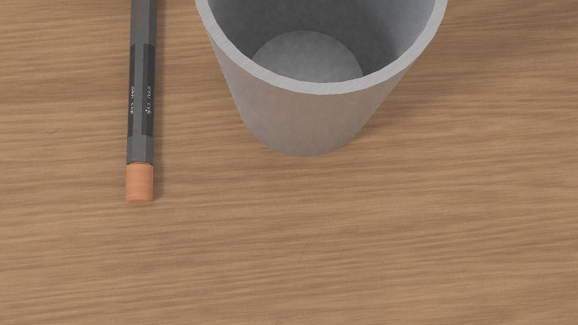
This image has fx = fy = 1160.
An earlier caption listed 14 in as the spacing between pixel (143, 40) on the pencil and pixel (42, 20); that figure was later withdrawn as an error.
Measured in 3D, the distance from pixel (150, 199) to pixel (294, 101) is 3.7 in.
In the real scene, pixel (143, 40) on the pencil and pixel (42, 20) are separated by 1.4 in, point to point.
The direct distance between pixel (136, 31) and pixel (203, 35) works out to 0.9 in.
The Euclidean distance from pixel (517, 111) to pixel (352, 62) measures 2.3 in.
